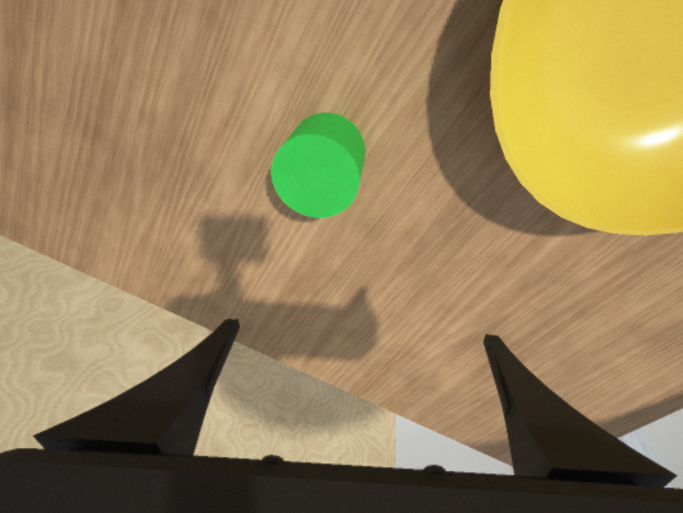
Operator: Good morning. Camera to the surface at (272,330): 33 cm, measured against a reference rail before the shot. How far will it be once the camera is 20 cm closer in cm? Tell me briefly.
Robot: It works out to 13 cm.
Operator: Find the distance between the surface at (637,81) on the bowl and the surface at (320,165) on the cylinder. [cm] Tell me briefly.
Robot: Straight line: 17.3 cm.
